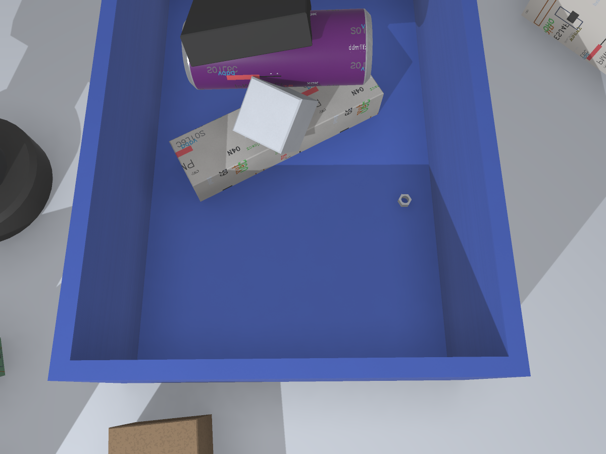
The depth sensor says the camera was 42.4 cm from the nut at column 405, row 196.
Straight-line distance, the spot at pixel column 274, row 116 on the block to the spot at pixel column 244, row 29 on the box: 6.1 cm.
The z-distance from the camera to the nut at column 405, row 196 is 42.4 cm.
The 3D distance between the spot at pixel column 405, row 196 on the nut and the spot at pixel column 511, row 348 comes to 17.8 cm.
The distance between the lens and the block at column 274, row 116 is 35.6 cm.
